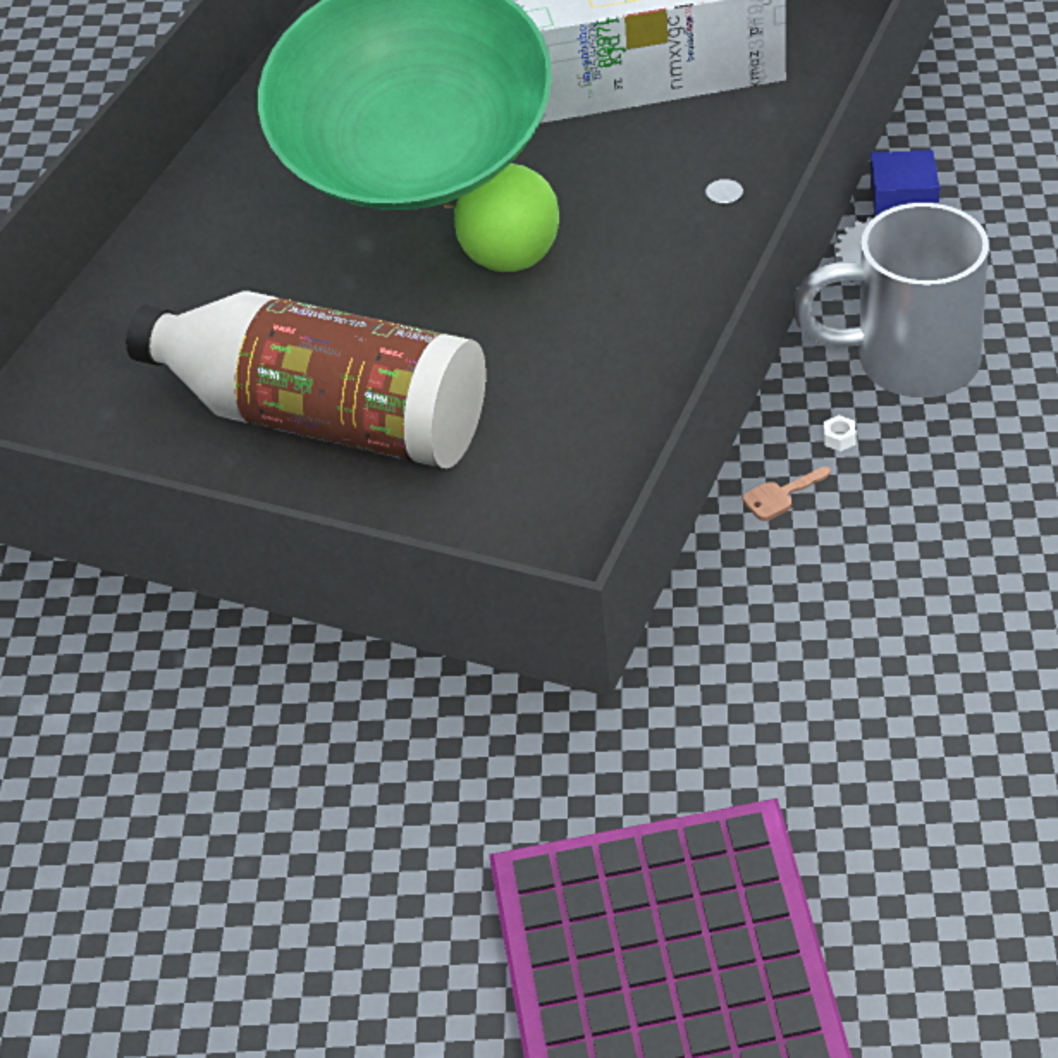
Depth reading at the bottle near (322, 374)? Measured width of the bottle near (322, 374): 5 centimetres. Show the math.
Physical span = 5.0 cm (as stated)
Endpoints: (289, 432), (318, 307)
Apparent span = √((318 - 289)² + (432 - 307)²) = 128 px
Focal length ≈ 2390 px
Distance from the camera = focal length · physical span / apparent span = 2390 · 5.0 / 128 = 93.4 cm
